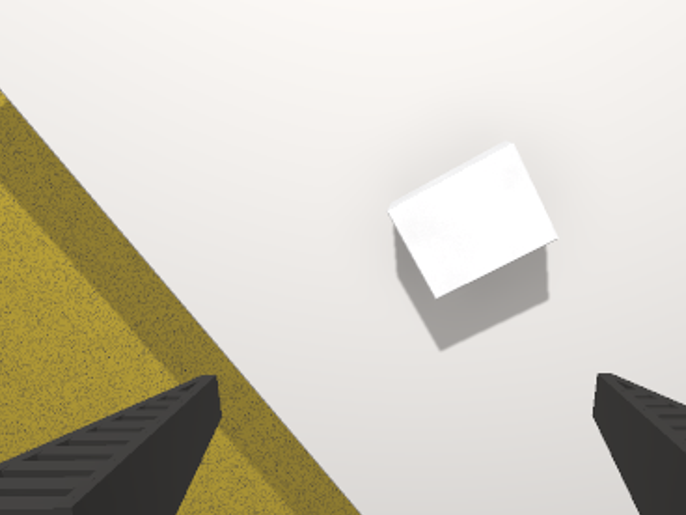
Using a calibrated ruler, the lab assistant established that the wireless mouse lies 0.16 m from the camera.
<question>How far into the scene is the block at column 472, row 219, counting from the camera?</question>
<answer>0.235 m</answer>
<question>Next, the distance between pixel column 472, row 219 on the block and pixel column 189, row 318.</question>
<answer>1.185 m</answer>
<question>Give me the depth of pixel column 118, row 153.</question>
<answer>0.288 m</answer>
